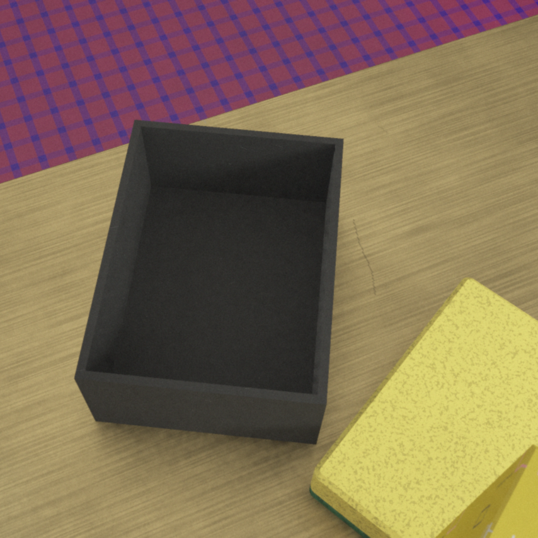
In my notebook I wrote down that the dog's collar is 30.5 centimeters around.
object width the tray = 9.1 centimeters
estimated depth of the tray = 35.5 centimeters
